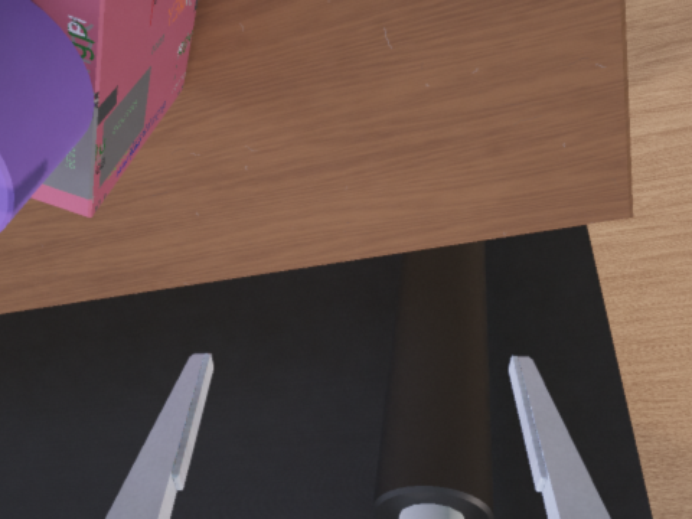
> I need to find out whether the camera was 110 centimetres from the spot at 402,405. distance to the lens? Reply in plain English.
The spot at 402,405 has a depth from the camera of 48.7 centimetres.
